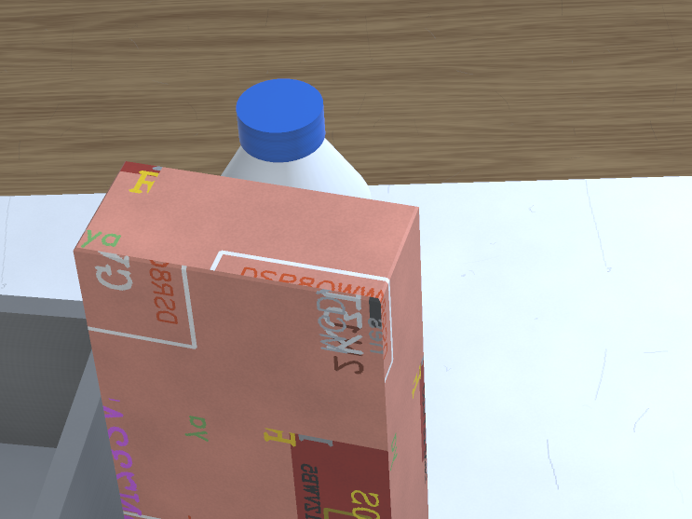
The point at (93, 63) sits 208.3 cm from the camera.
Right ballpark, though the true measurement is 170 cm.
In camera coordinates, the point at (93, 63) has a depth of 170 cm.
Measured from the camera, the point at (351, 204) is 47.3 cm away.
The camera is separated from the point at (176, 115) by 164.1 cm.
